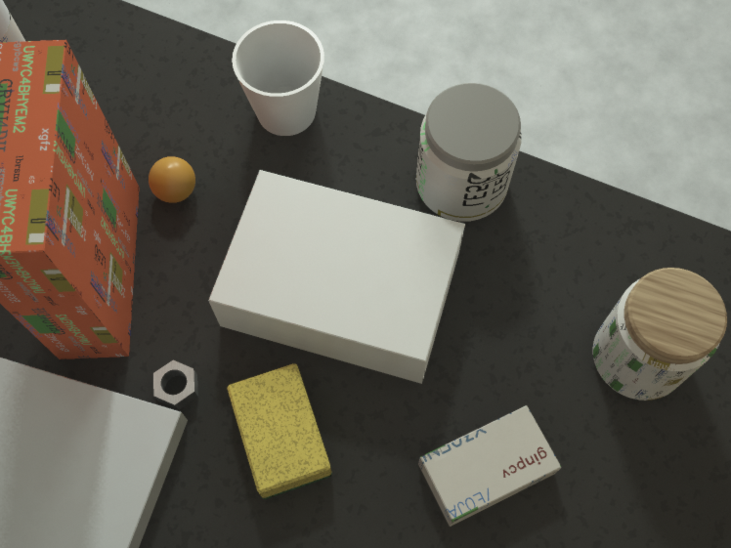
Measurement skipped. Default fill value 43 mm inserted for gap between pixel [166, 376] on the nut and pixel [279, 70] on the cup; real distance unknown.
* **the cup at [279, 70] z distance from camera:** 820 mm
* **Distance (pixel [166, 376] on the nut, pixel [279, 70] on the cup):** 295 mm
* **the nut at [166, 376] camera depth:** 724 mm
